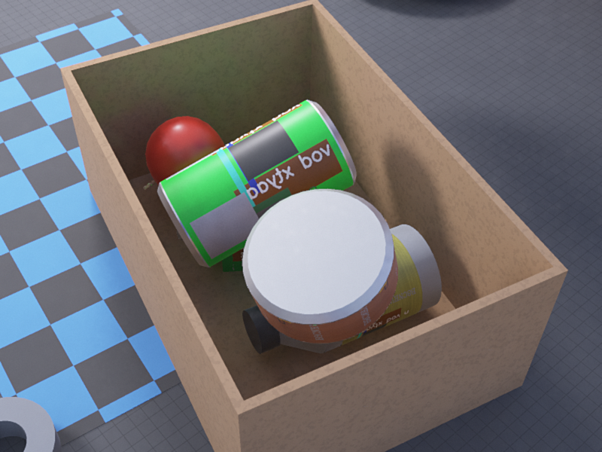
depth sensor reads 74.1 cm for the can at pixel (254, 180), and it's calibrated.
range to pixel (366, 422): 65.9 cm
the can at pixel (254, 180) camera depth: 74.1 cm
